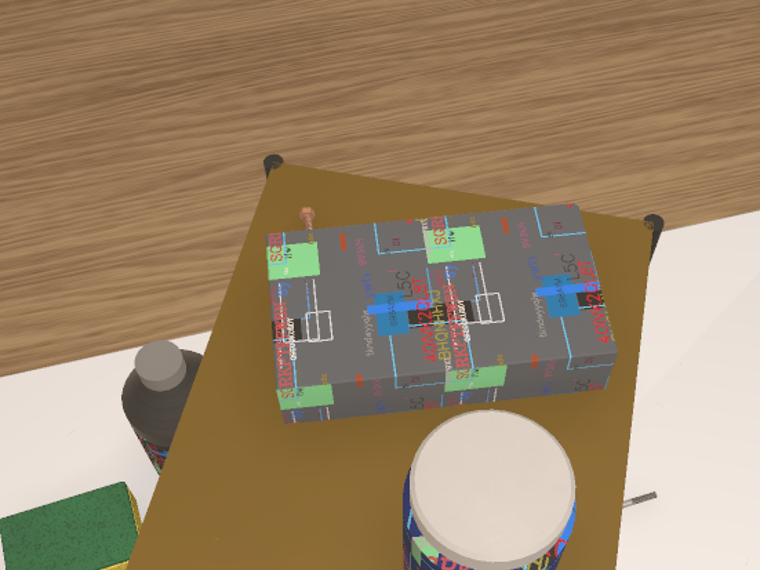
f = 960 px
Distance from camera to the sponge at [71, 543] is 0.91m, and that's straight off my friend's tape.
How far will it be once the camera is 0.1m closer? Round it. That would be 0.81m.
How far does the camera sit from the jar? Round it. The depth is 0.51m.
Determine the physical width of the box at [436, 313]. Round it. 0.14m wide.
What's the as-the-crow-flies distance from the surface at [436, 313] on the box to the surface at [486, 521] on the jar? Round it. It comes to 0.21m.
